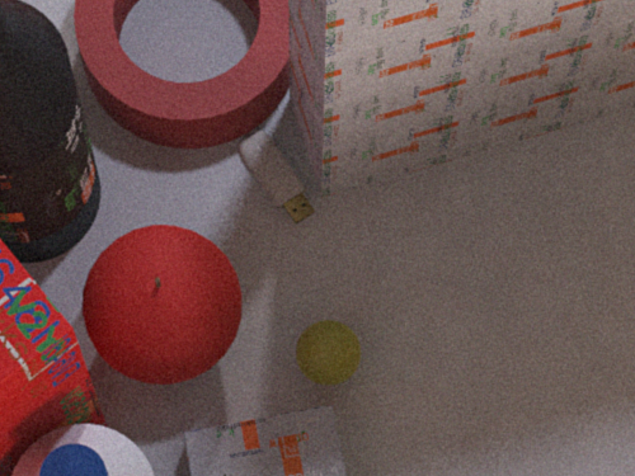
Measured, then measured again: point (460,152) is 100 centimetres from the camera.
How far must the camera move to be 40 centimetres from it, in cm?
60

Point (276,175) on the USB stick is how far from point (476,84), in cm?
10.9

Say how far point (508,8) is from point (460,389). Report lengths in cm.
18.4

